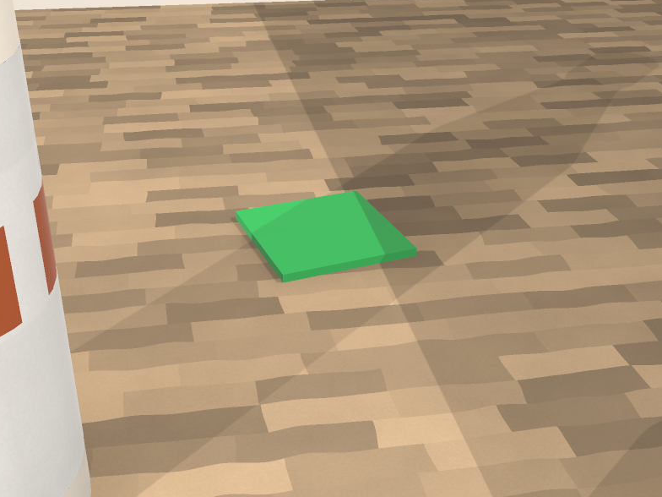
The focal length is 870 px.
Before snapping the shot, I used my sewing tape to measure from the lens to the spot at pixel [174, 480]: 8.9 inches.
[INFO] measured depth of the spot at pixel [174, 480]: 8.9 inches
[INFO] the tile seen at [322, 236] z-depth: 13.4 inches
